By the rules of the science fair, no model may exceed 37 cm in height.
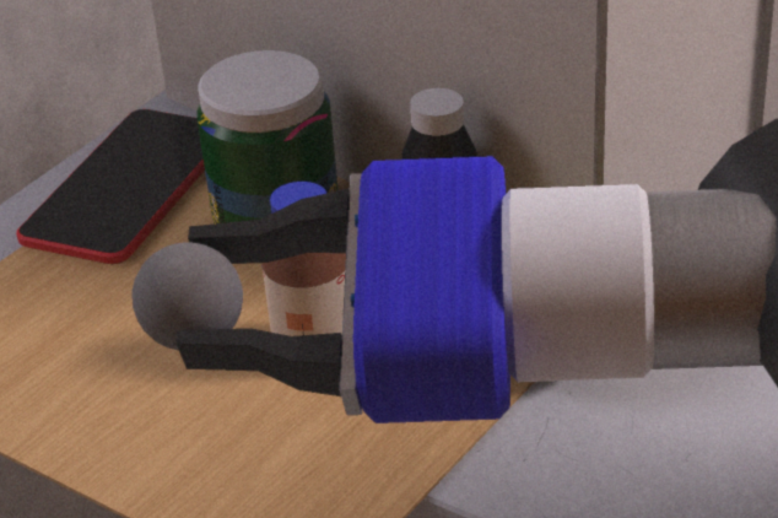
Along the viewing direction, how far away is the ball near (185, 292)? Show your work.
Real span ≈ 3.8 cm
Edges: (135, 313), (235, 272)
Span in pixels = √((235 − 135)² + (313 − 272)²) = 108 px
Focal length ≈ 1670 px
Distance from the camera = focal length × real span ÷ span in pixels = 1670 × 3.8 ÷ 108 = 58.8 cm
